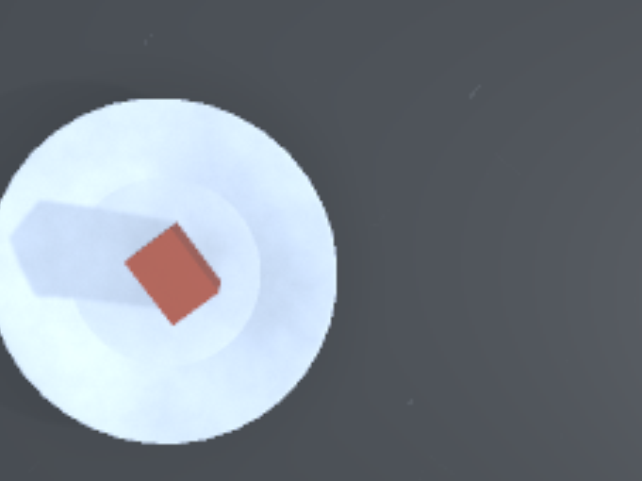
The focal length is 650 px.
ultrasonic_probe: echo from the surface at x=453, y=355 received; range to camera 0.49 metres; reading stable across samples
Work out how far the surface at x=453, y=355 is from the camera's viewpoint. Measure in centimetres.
49 cm
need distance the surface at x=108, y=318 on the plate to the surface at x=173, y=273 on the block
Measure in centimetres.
around 8 cm
